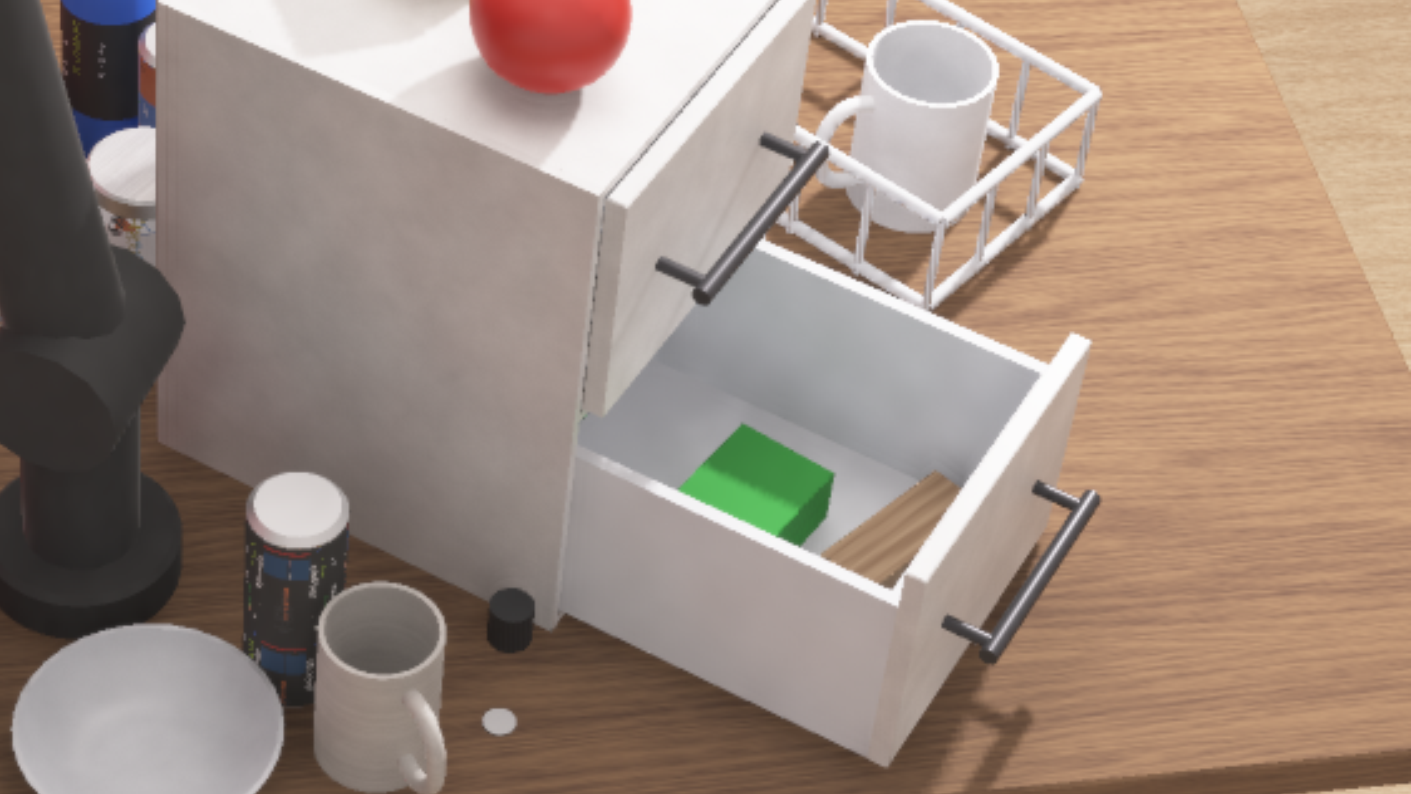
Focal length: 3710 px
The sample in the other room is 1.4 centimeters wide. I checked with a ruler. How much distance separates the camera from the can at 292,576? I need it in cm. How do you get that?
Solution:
True size ≈ 5.2 cm
Edge pixels: (244, 590), (345, 590)
Size in pixels = 345 − 244 = 101 px
Depth = focal length × true size / size in pixels = 3710 × 5.2 / 101 = 191.0 cm
